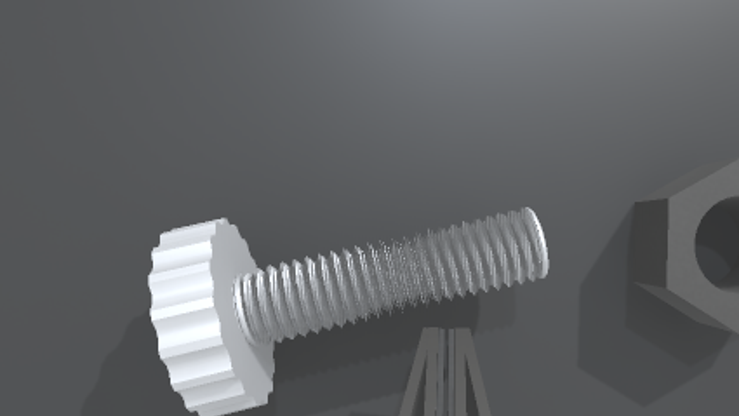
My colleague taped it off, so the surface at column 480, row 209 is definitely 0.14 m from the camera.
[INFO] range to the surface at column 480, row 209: 0.14 m.
